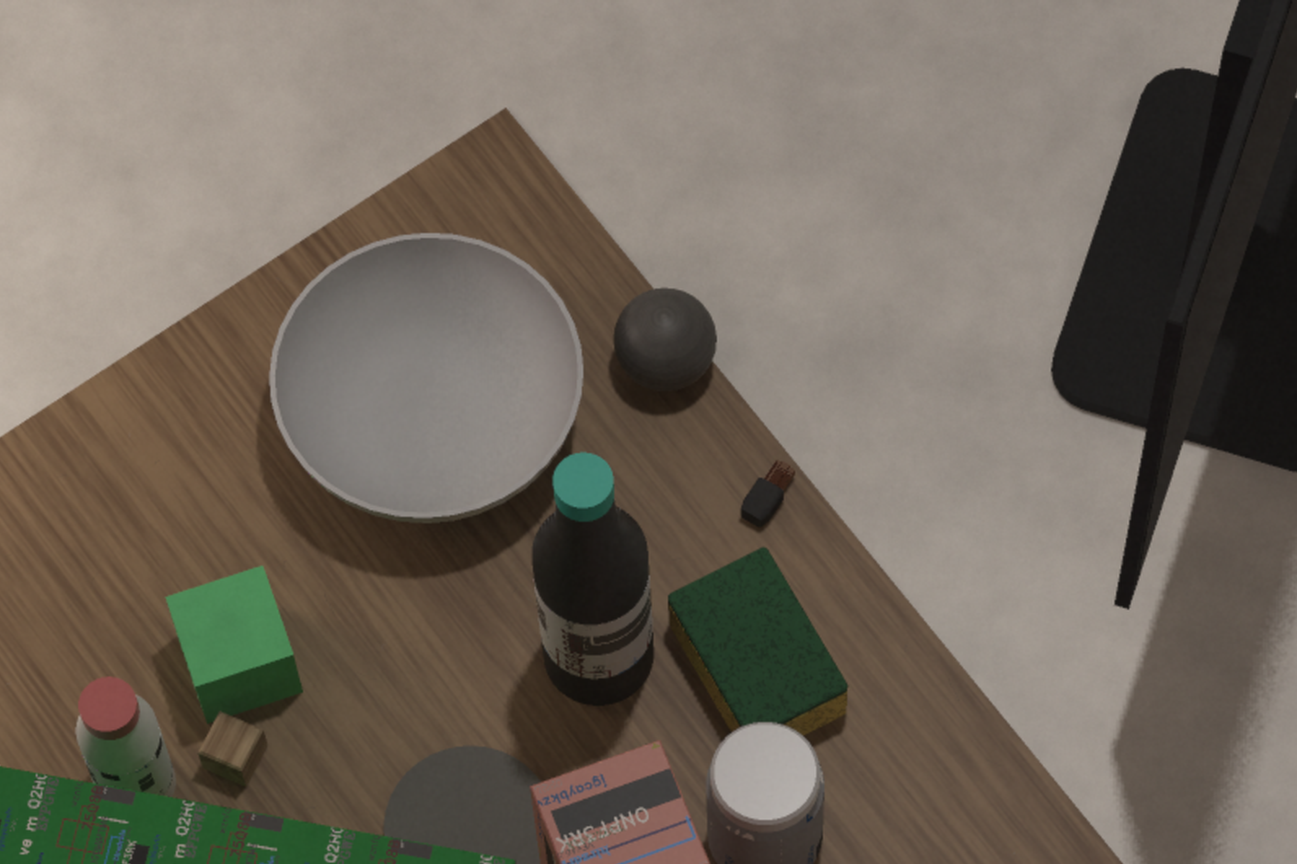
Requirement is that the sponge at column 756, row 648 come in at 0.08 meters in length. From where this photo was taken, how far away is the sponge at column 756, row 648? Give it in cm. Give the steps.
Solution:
True size ≈ 10.0 cm
Edges: (711, 573), (804, 734)
Size in pixels = √((804 − 711)² + (734 − 573)²) = 186 px
Focal length ≈ 4640 px
Distance = focal length × true size / size in pixels = 4640 × 10.0 / 186 = 249.5 cm
